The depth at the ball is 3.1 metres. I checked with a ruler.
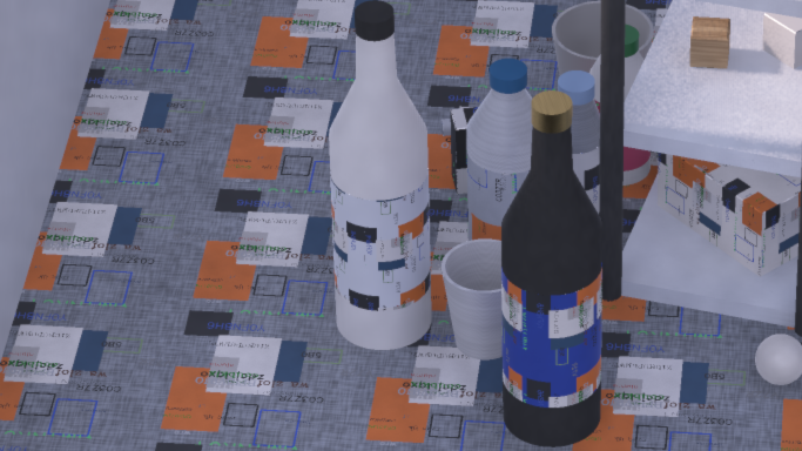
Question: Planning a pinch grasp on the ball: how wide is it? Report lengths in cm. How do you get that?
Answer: Depth ≈ 310.0 cm (your figure)
Edge pixels: (762, 377), (798, 341)
Size in the image = √((798 − 762)² + (377 − 341)²) = 51 px
Focal length ≈ 4010 px
Real size = depth × size in the image ÷ focal length = 310.0 × 51 ÷ 4010 = 3.9 cm
